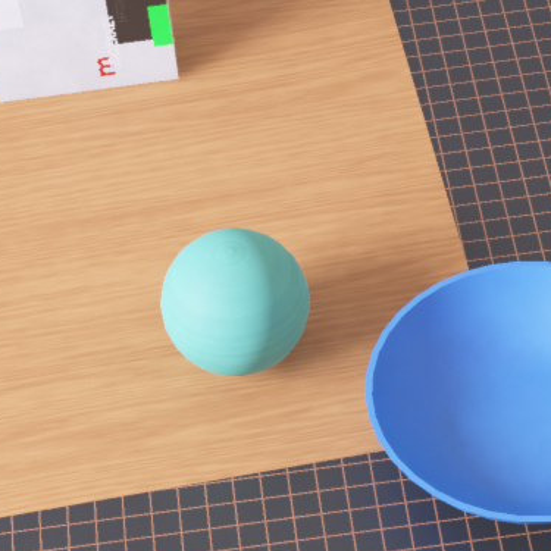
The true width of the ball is 2.6 in.
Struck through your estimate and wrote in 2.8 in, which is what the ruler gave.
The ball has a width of 2.8 in.
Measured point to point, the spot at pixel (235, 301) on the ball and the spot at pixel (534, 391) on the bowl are 6 in apart.
